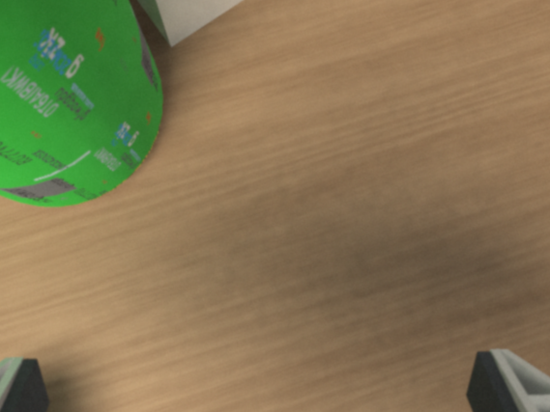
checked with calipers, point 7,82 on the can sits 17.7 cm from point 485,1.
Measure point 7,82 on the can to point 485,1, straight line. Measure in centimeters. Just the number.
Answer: 17.7
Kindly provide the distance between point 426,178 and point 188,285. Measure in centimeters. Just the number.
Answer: 9.1
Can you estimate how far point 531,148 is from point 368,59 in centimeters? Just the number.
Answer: 6.6
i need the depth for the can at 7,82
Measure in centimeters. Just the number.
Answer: 9.6
